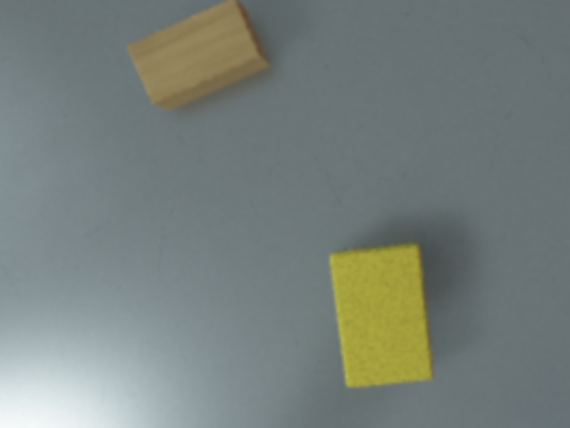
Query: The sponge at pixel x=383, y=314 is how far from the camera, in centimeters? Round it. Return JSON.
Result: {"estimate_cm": 40}
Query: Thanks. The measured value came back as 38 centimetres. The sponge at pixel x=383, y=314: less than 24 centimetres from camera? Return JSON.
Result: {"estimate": false}
